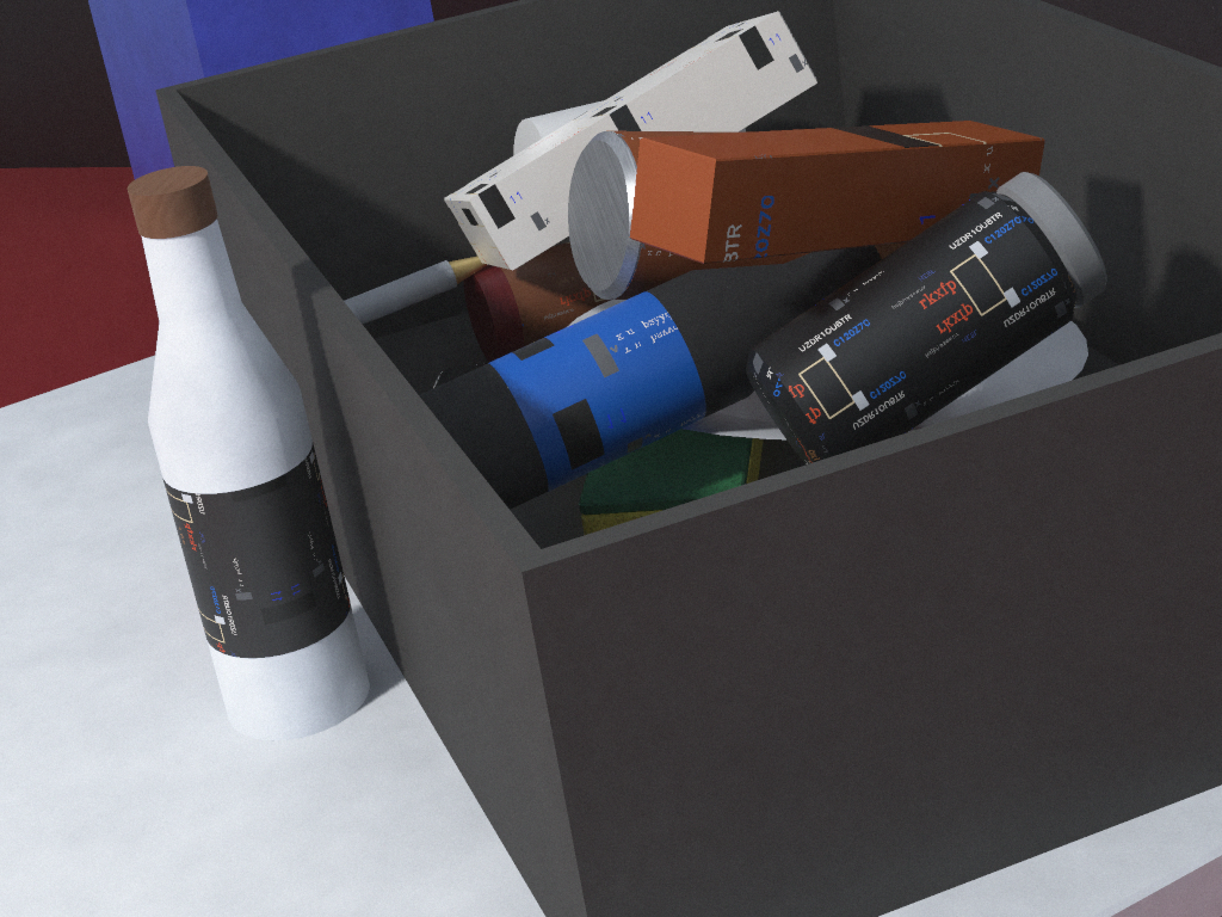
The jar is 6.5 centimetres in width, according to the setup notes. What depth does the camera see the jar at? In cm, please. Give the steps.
True span ≈ 6.5 cm (from the question)
Edges: (885, 258), (972, 387)
Apparent span = √((972 − 885)² + (387 − 258)²) = 156 px
Focal length ≈ 2140 px
Depth = focal length × true span ÷ apparent span = 2140 × 6.5 ÷ 156 = 89.2 cm
